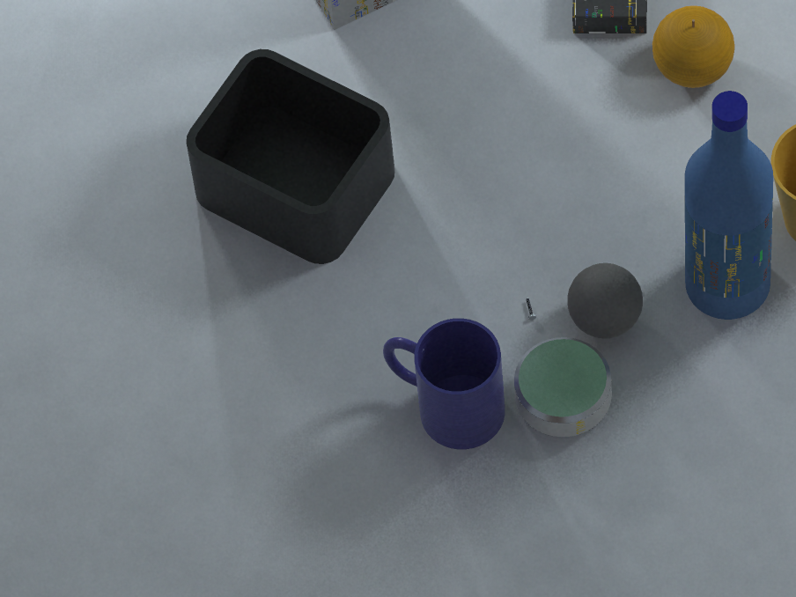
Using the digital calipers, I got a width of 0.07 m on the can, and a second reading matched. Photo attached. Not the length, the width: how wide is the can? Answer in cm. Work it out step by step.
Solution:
Physical size ≈ 7.0 cm (as stated)
So the width is 7.0 cm.
